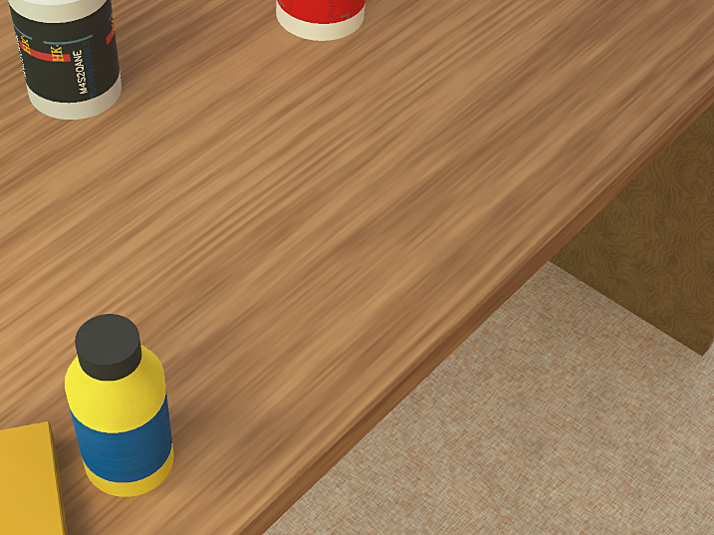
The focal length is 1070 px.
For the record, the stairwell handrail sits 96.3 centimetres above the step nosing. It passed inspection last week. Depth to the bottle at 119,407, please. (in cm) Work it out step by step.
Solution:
Actual span ≈ 4.6 cm
Endpoints: (71, 411), (166, 398)
Apparent span = √((166 − 71)² + (411 − 398)²) = 96 px
Distance from the camera = focal length × actual span ÷ apparent span = 1070 × 4.6 ÷ 96 = 51.3 cm
